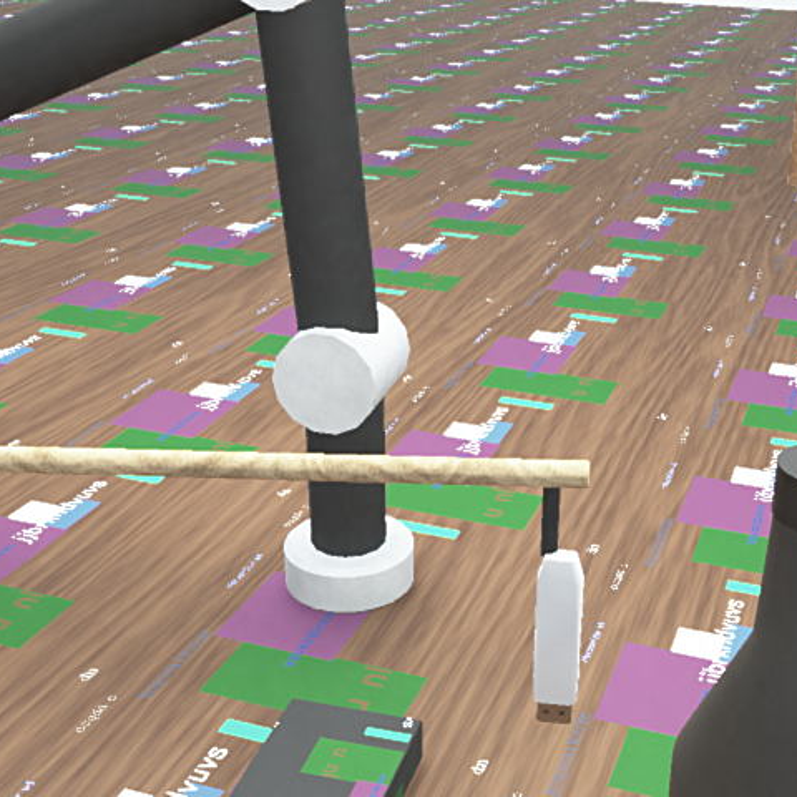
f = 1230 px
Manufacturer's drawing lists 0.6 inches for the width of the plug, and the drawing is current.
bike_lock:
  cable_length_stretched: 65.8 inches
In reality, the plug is 0.6 inches wide.
